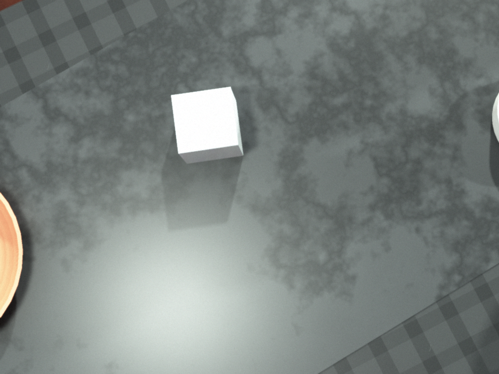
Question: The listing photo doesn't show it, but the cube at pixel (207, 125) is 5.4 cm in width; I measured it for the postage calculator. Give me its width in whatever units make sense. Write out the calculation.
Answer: True size = 5.4 cm, as given
Answer: 5.4 cm
